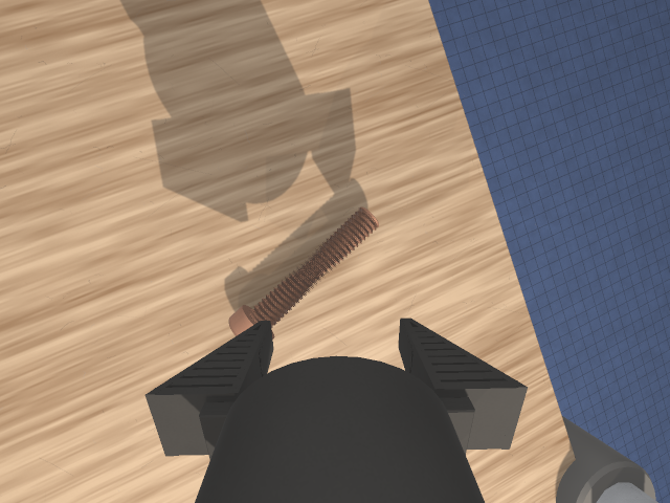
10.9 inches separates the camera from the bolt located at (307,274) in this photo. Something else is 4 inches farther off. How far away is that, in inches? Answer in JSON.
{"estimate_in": 14.9}

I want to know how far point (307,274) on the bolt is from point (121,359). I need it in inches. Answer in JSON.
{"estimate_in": 7.5}

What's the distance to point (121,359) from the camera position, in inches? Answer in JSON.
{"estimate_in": 11.1}

